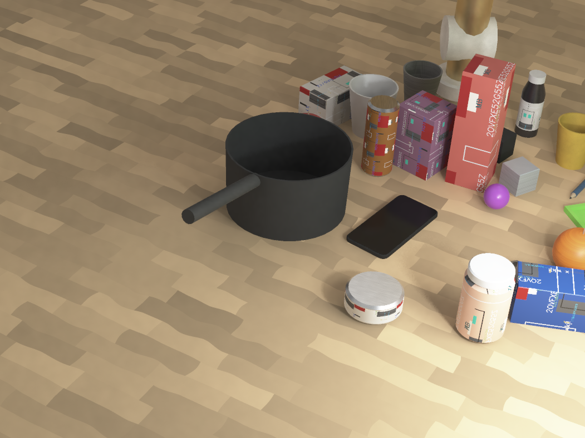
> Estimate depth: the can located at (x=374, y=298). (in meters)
1.53 meters
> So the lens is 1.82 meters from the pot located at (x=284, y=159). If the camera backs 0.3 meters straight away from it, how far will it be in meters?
2.12 meters
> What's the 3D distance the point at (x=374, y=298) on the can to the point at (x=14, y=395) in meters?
0.5 meters
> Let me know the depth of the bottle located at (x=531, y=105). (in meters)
1.93 meters
